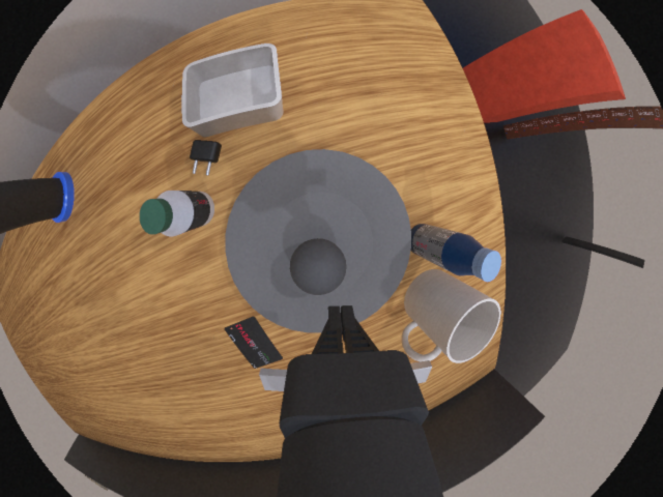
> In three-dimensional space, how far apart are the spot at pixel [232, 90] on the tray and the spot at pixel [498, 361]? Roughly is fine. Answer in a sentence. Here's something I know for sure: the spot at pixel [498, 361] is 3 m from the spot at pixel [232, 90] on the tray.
The segment joining the spot at pixel [232, 90] on the tray and the spot at pixel [498, 361] has a length of 3 m.
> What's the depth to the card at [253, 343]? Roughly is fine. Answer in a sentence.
The card at [253, 343] has a depth from the camera of 0.29 m.
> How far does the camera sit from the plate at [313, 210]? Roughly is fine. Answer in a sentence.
The camera is separated from the plate at [313, 210] by 0.26 m.
